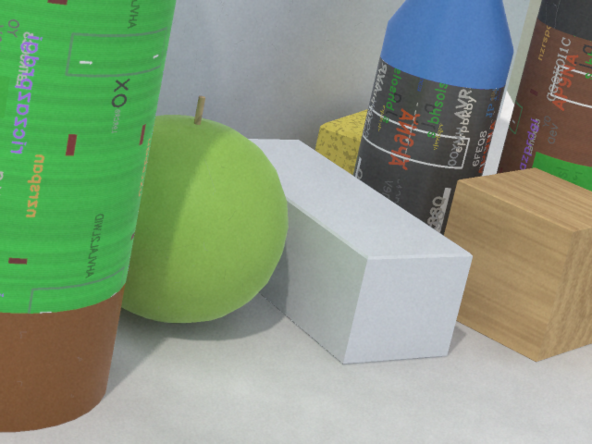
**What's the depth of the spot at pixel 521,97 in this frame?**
65.8 cm

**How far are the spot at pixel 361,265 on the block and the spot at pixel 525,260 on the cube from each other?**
8.2 cm

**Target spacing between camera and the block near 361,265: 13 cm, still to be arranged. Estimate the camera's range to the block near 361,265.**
54.1 cm

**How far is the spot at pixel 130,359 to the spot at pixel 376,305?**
9.2 cm

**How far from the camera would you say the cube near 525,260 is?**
58.9 cm

